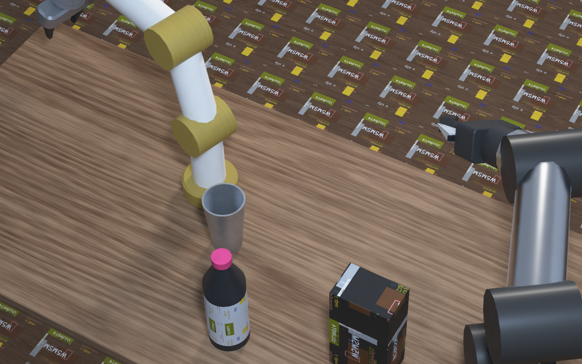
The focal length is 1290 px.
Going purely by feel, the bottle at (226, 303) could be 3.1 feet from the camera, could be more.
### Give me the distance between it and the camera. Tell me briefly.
Approximately 6.2 feet.

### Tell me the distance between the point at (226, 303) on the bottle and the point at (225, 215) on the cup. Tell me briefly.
Around 0.6 feet, point to point.

